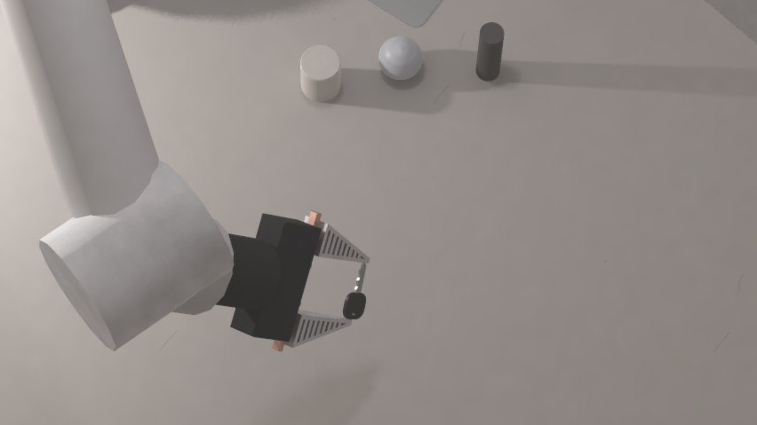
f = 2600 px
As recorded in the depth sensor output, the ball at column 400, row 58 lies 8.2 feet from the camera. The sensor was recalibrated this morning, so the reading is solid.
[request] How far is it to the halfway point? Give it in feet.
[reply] 4.1
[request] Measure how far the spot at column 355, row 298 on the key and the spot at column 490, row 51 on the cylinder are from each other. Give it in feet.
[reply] 1
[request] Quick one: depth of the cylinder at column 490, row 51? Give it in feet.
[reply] 8.1
